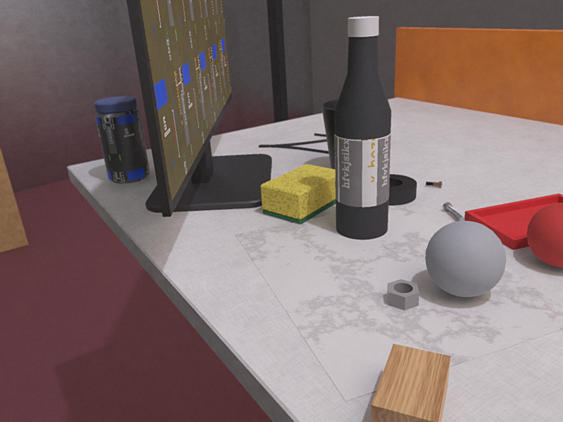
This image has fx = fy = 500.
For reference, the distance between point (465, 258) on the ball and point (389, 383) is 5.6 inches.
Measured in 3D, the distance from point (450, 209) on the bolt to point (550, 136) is 16.2 inches.
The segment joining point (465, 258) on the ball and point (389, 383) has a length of 5.6 inches.
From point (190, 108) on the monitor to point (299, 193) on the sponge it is 6.3 inches.
